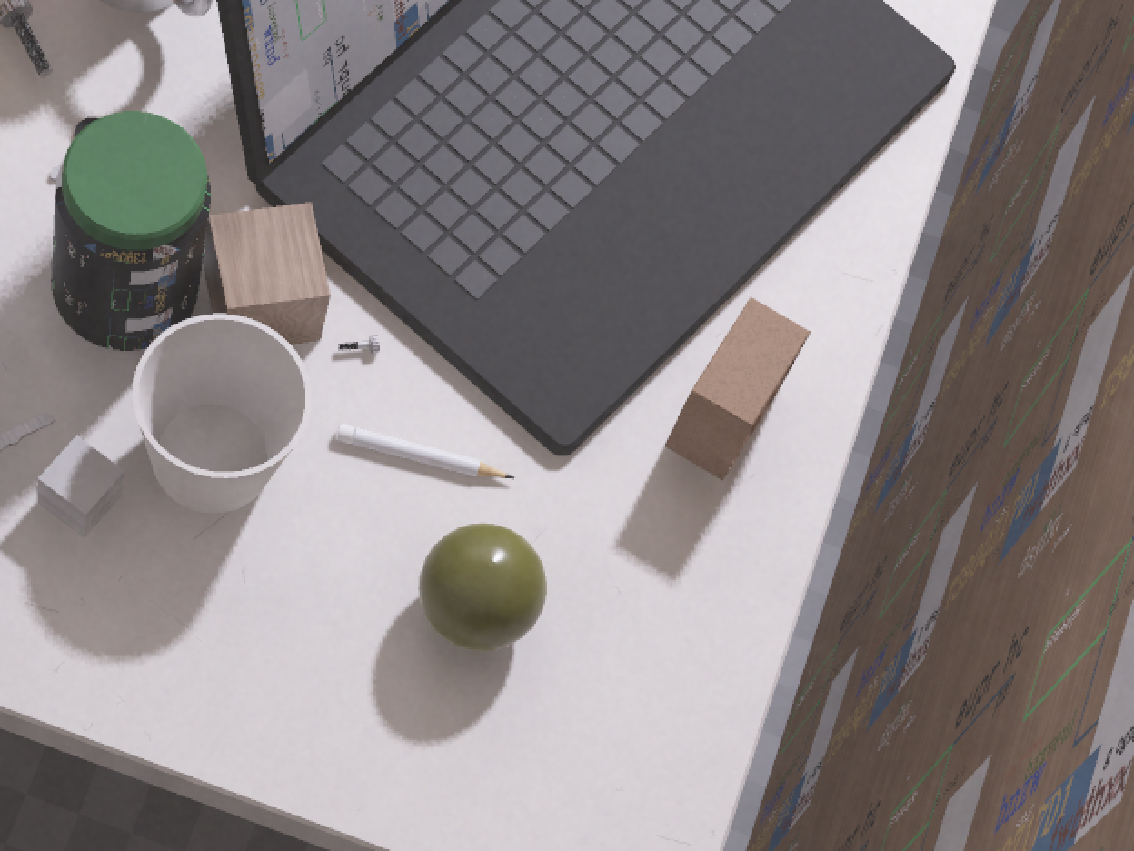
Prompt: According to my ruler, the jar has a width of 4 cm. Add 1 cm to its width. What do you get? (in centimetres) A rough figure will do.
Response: 5 cm

